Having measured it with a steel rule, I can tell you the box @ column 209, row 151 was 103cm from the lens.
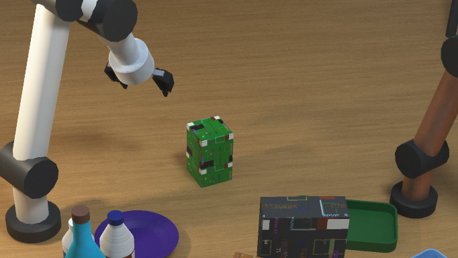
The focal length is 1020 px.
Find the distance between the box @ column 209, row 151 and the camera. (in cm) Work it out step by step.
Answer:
Depth = 103.0 cm (as stated)
Answer: 103.0 cm
